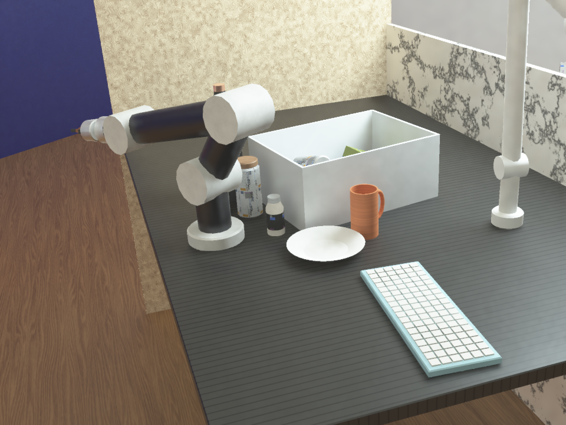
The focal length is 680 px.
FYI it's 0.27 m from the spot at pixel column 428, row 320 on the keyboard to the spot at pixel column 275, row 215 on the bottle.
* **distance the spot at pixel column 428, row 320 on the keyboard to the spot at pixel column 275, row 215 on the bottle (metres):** 0.27
